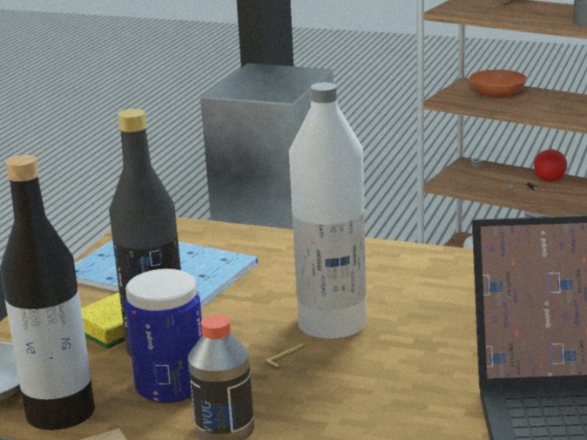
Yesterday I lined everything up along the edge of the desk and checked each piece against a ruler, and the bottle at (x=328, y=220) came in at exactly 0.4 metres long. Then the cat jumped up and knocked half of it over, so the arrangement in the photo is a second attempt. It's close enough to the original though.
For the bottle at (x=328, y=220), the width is 0.1 metres.
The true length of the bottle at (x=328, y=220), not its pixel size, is 0.4 metres.
